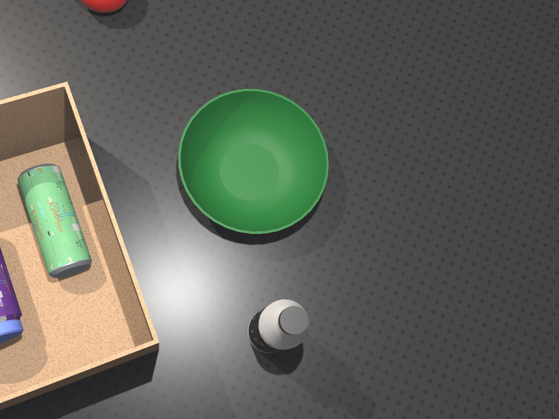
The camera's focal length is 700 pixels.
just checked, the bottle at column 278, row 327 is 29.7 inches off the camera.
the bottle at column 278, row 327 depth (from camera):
29.7 inches.
